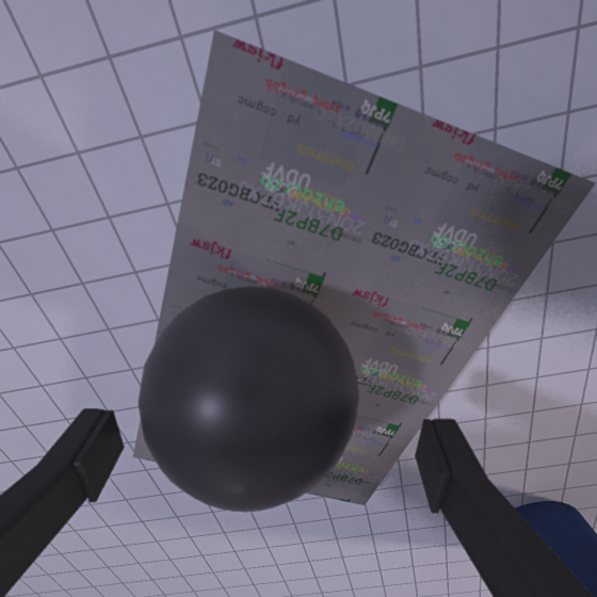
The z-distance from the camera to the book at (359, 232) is 12.3 centimeters.
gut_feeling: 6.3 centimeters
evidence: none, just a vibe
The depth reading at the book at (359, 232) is 12.3 centimeters.
